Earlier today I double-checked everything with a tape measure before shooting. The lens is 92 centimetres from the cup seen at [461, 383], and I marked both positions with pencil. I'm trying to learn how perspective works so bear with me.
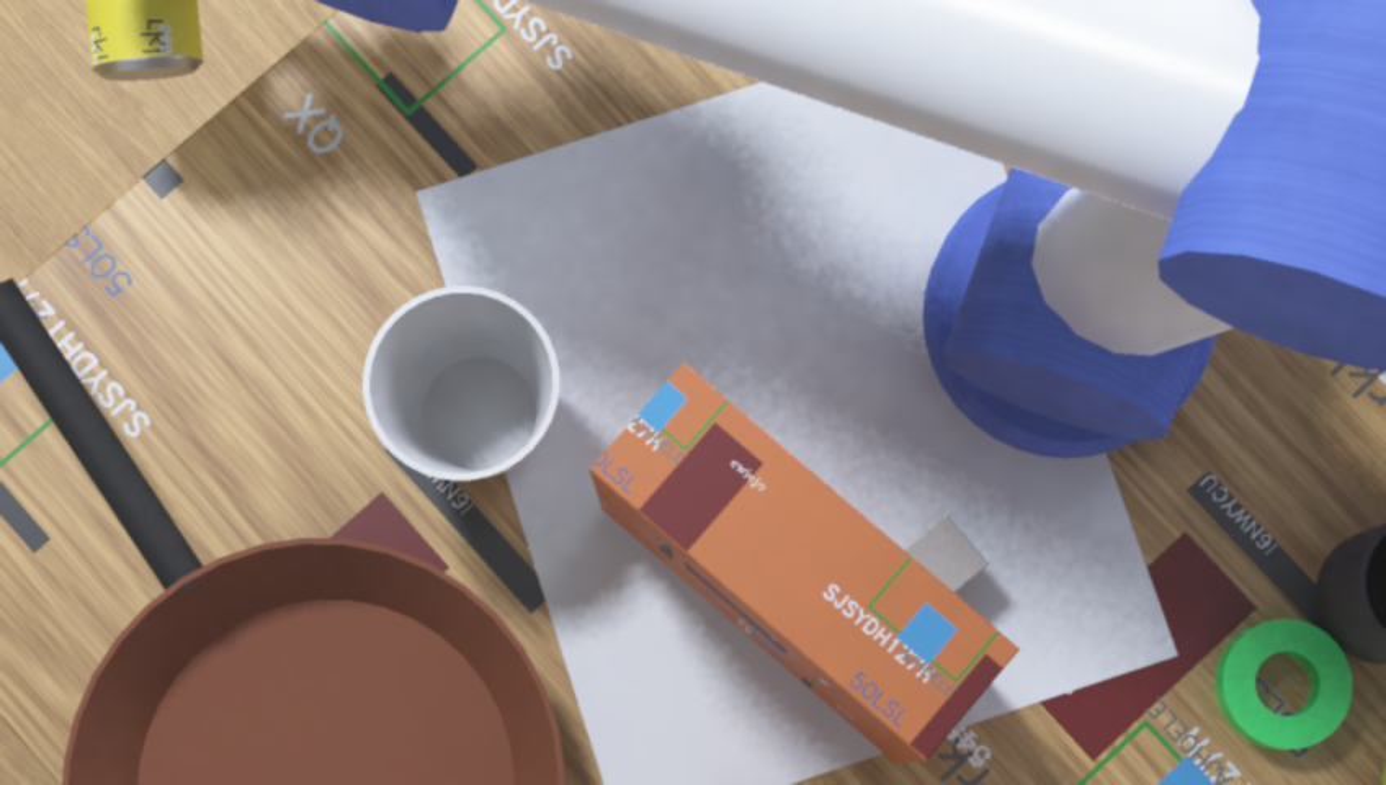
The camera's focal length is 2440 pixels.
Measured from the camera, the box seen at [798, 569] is 79.1 centimetres away.
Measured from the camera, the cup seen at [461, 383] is 92 centimetres away.
